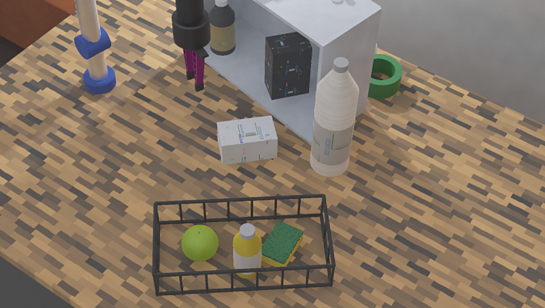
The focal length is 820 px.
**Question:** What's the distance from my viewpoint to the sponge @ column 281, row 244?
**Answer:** ~1.68 m

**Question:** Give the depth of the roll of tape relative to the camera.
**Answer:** ~2.03 m

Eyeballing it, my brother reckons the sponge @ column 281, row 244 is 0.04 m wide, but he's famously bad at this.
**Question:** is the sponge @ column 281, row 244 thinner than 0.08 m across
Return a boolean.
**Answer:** true

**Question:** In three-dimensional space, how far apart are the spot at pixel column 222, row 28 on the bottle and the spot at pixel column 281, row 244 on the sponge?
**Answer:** ~0.61 m

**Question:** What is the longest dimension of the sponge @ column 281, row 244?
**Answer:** ~0.09 m

